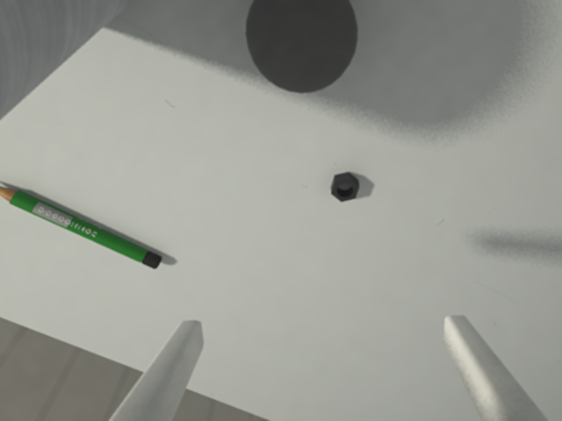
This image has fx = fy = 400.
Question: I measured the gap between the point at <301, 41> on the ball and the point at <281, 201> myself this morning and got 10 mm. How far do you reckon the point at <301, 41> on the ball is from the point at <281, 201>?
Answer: It looks closer to 10.1 cm, so I'd double-check that 10 mm.

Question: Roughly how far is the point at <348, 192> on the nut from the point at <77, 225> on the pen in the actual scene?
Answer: roughly 14.7 cm

